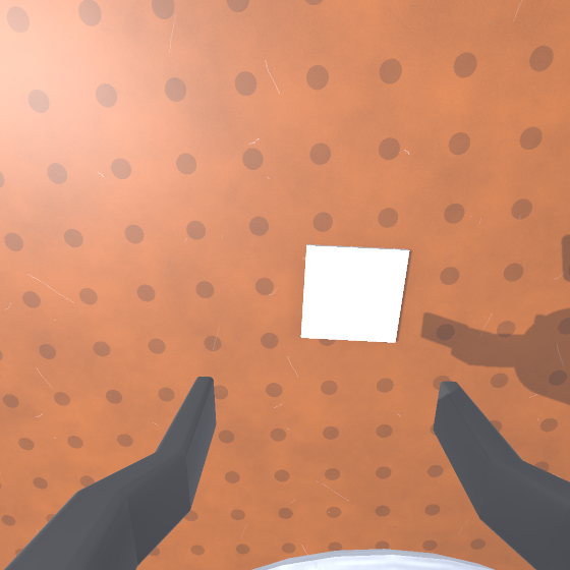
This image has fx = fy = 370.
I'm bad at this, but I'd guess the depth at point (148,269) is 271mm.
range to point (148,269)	249mm.
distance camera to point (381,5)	198mm.
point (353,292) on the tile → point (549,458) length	209mm.
